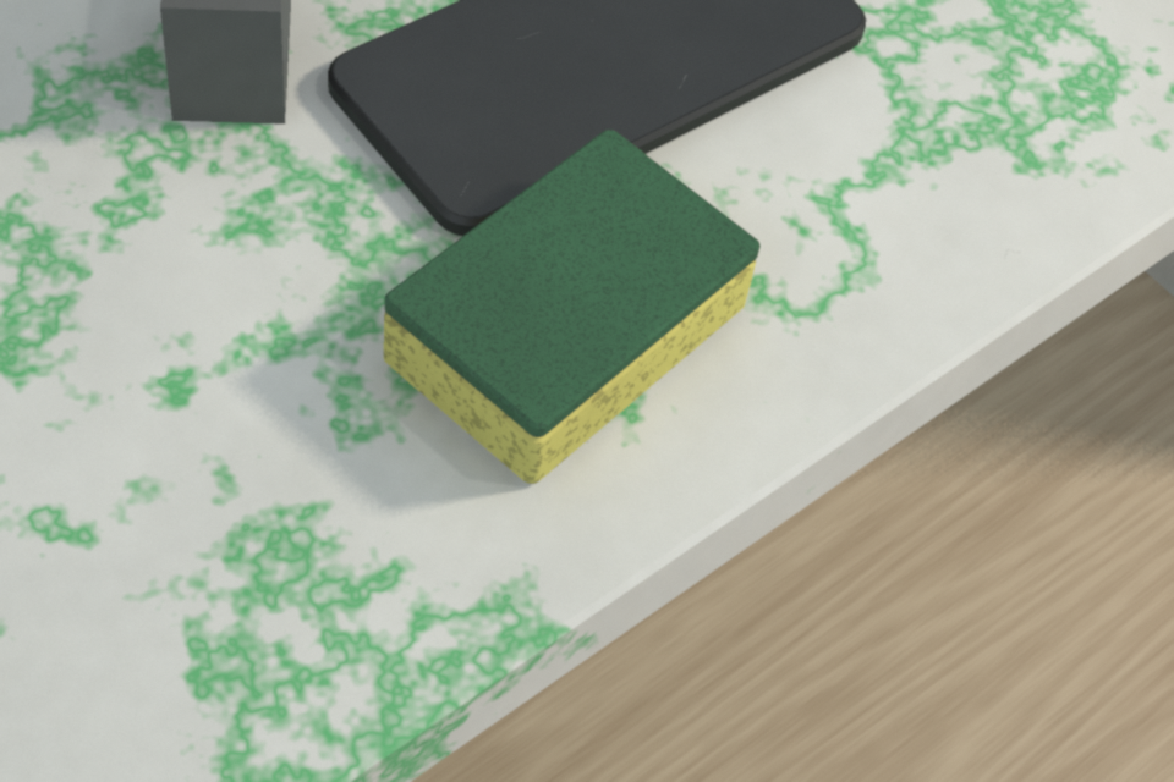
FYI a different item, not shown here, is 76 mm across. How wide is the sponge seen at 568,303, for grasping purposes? Close to 63 mm.
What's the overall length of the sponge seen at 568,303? Roughly 93 mm at its longest.
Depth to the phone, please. That's 616 mm.
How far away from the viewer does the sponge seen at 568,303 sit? Its depth is about 543 mm.
